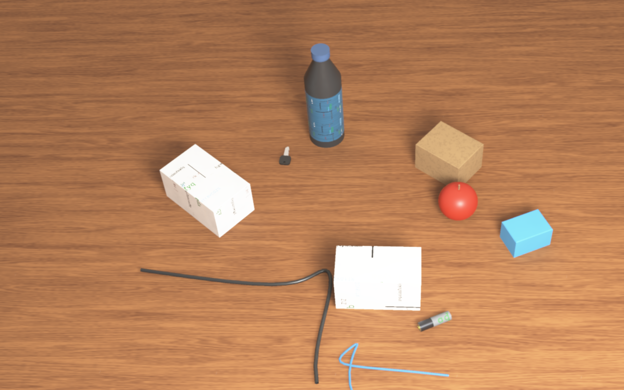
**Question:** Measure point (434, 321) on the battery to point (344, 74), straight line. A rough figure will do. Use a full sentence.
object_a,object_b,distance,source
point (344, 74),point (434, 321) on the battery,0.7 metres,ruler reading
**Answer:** The 3D distance between point (434, 321) on the battery and point (344, 74) comes to 0.7 metres.

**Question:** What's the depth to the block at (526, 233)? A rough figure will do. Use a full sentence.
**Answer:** Seen from the camera, the block at (526, 233) lies at a depth of 1.8 metres.

